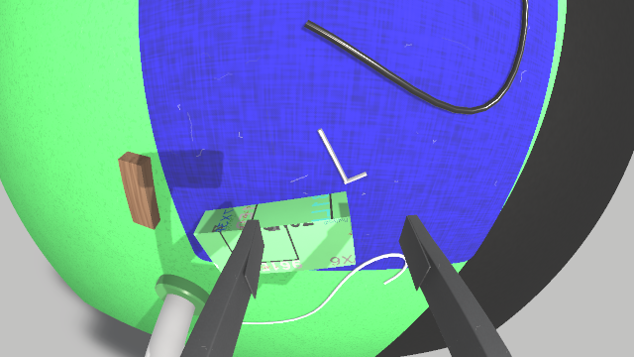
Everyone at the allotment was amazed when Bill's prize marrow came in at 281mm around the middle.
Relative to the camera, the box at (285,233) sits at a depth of 168mm.
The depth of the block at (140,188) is 168mm.
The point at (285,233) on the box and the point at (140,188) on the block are 138mm apart.
